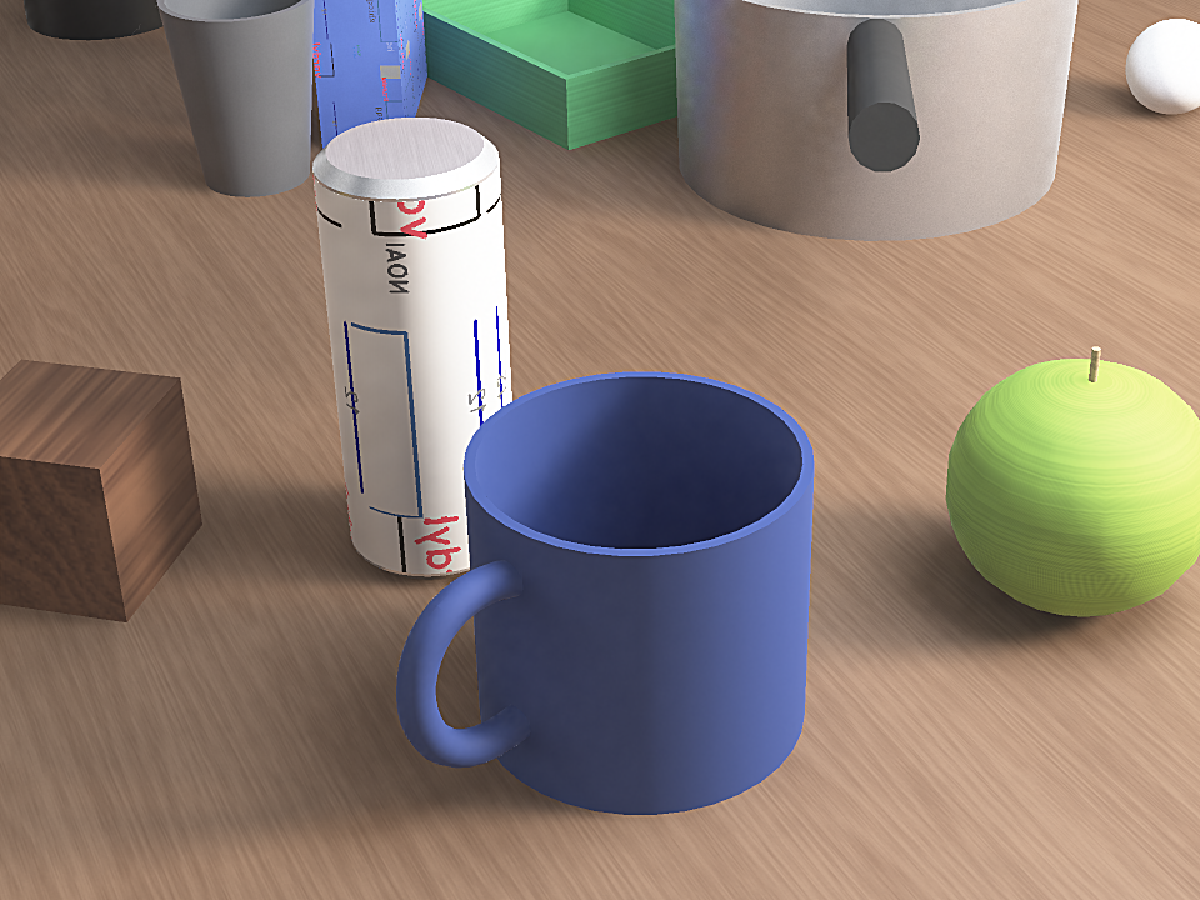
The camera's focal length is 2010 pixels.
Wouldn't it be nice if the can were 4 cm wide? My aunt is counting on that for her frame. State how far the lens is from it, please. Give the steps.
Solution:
Real span ≈ 5.2 cm
Edges: (331, 353), (507, 343)
Span in pixels = √((507 − 331)² + (353 − 343)²) = 176 px
Distance from the camera = focal length × real span / span in pixels = 2010 × 5.2 / 176 = 59.4 cm
